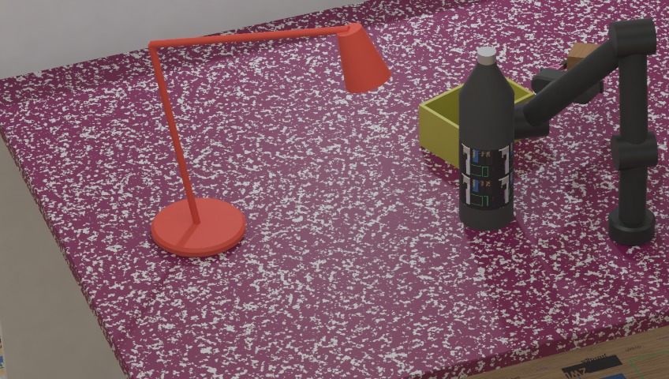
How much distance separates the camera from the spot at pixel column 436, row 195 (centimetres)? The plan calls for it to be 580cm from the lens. 475
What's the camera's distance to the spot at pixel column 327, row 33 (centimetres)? 438
